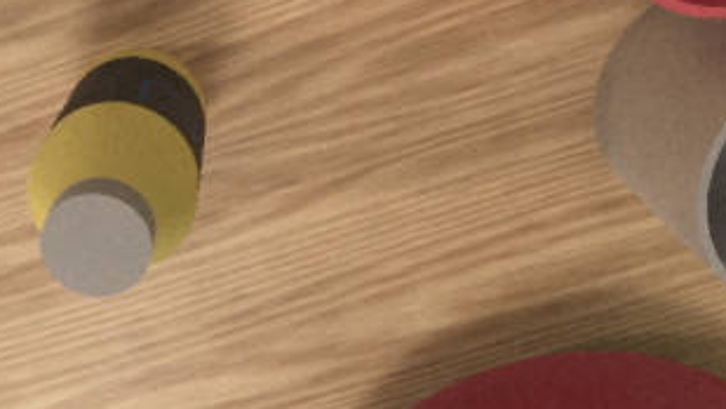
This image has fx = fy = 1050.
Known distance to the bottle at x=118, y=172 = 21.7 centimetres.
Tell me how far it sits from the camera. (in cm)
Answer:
21.7 centimetres
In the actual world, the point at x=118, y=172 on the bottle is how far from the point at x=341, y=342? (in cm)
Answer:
13.2 centimetres
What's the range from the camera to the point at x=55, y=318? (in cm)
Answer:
31.7 centimetres
